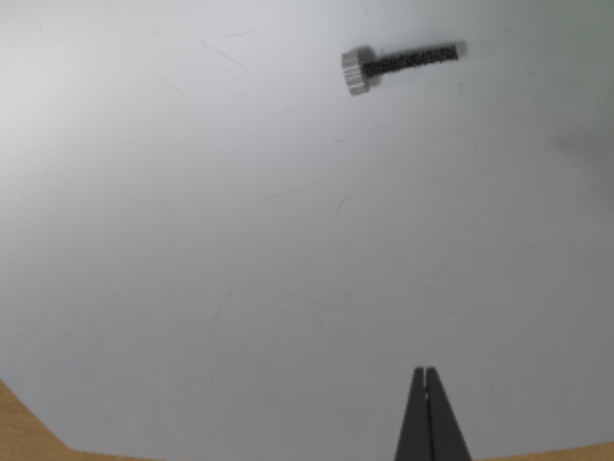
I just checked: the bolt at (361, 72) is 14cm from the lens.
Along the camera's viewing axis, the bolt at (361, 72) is 14cm out.
